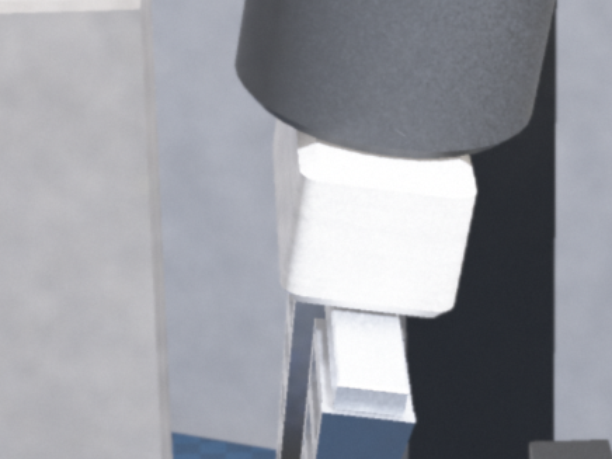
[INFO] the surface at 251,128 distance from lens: 277 cm
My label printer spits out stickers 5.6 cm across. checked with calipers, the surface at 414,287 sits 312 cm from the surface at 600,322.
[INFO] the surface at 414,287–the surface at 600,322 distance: 312 cm
